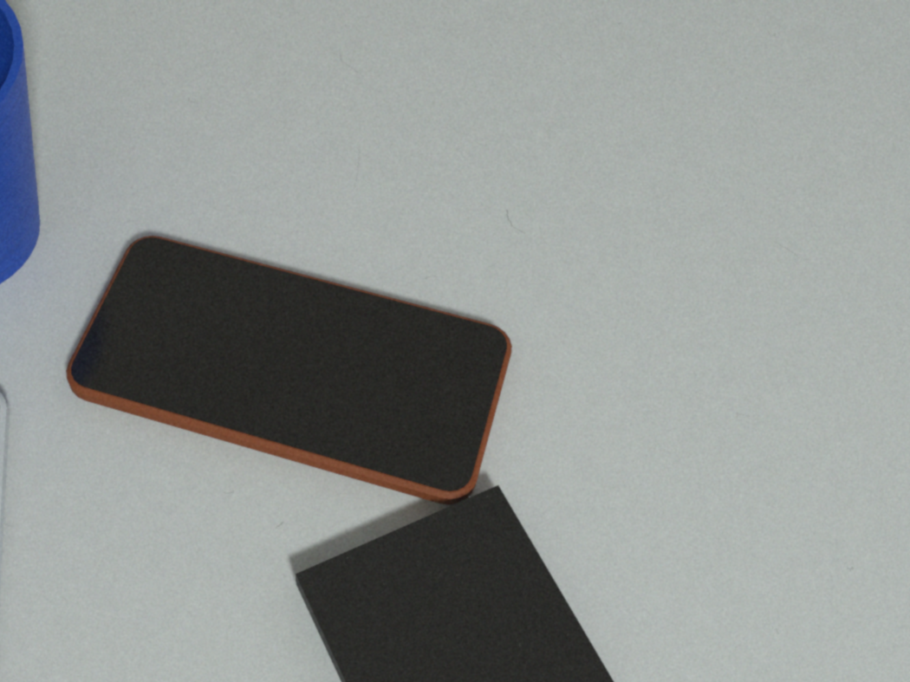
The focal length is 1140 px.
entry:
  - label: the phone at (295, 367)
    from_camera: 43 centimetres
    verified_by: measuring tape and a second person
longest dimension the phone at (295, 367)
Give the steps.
Distance = 43.0 cm (your figure)
Edge pixels: (96, 308), (493, 421)
Size in pixels = √((493 − 96)² + (421 − 308)²) = 413 px
Real size = distance × size in pixels ÷ focal length = 43.0 × 413 ÷ 1140 = 15.6 cm
